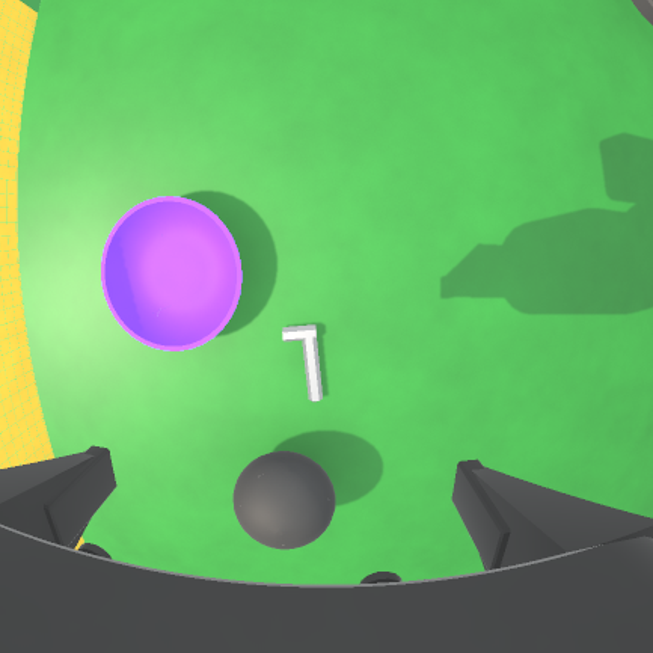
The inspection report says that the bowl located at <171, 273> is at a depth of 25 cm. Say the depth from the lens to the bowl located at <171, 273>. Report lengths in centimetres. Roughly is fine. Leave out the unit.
25
